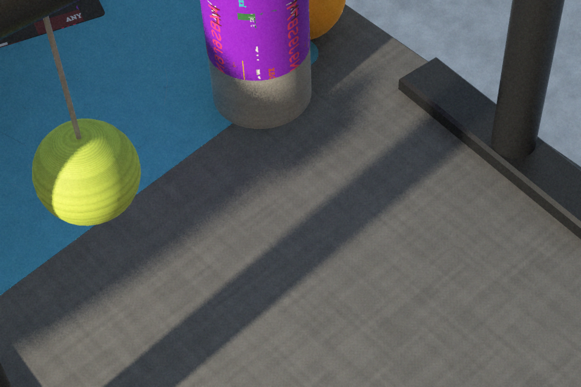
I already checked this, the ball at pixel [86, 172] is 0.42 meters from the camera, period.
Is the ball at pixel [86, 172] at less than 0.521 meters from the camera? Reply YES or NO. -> YES
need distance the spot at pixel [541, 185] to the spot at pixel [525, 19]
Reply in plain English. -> The vector from the spot at pixel [541, 185] to the spot at pixel [525, 19] has a length of 0.112 meters.
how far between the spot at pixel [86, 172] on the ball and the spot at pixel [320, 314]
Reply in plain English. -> From the spot at pixel [86, 172] on the ball to the spot at pixel [320, 314] it is 0.225 meters.
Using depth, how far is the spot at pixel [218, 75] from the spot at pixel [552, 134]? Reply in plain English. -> The straight-line distance between the spot at pixel [218, 75] and the spot at pixel [552, 134] is 1.42 meters.
